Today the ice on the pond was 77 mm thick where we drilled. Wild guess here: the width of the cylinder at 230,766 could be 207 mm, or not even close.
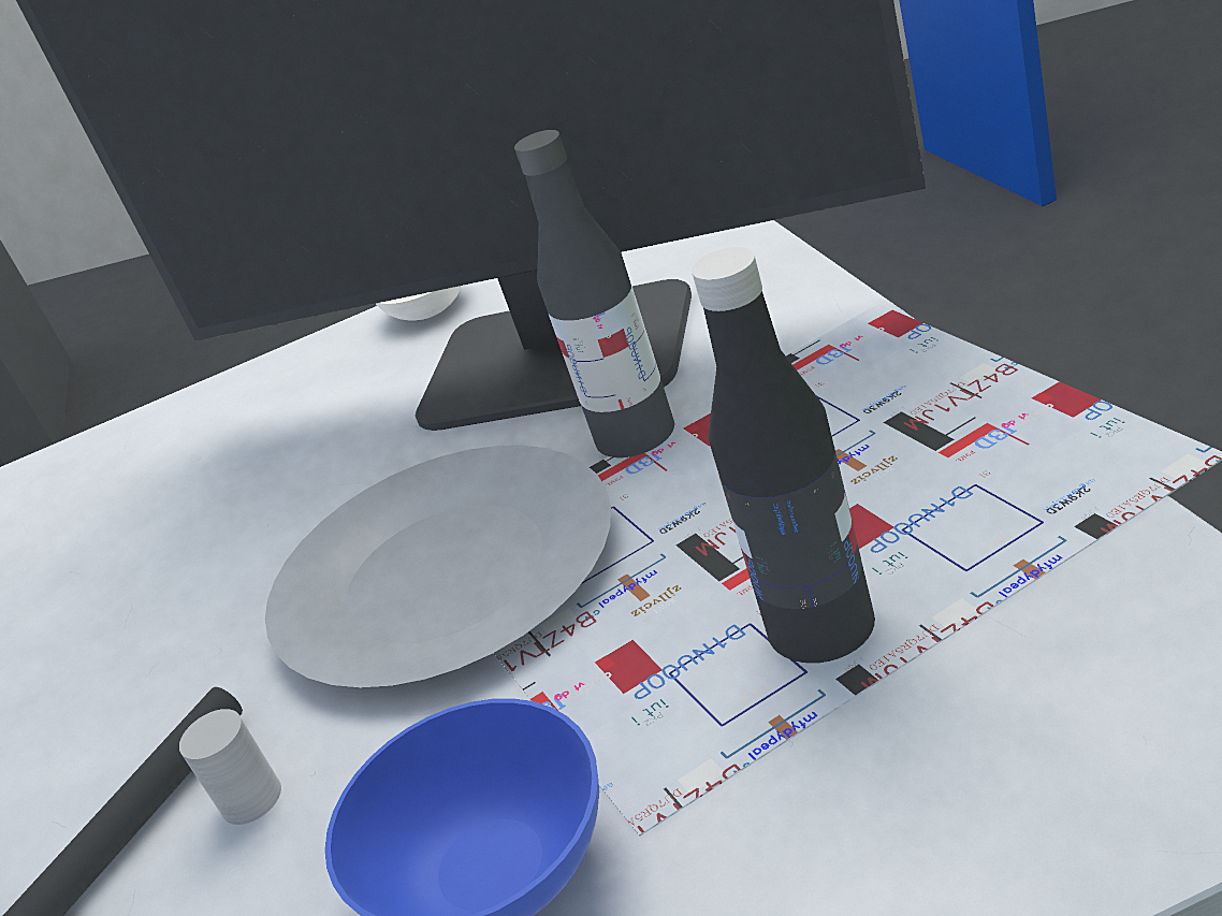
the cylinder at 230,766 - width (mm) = 37
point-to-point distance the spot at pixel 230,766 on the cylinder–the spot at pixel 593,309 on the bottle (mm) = 368
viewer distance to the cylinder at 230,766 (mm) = 729
